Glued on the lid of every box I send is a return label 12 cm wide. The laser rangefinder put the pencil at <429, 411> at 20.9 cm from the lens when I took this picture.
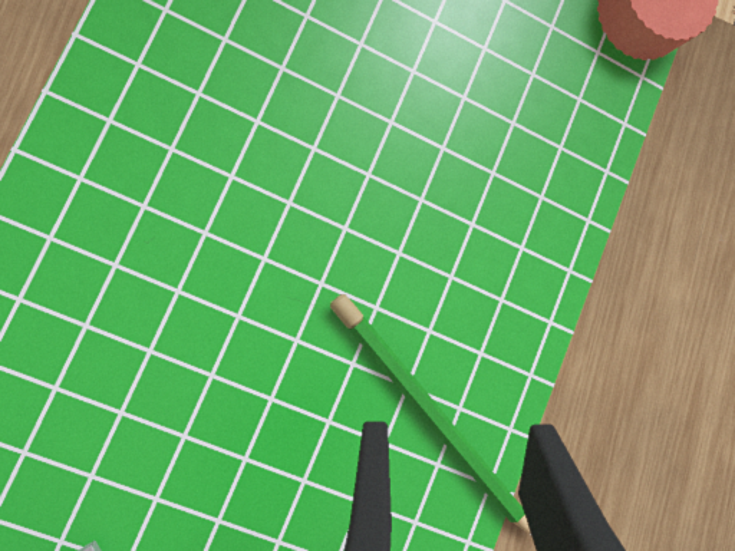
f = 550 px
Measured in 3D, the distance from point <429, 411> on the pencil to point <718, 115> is 19 cm.
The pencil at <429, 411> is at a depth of 20.9 cm.
